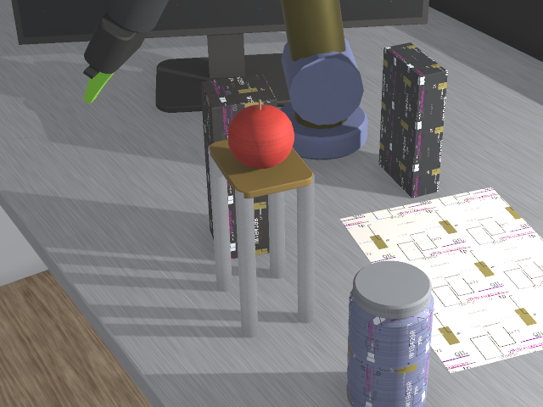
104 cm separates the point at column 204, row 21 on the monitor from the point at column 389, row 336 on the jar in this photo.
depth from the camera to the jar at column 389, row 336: 125.8 cm
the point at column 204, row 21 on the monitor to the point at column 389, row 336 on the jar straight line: 104 cm
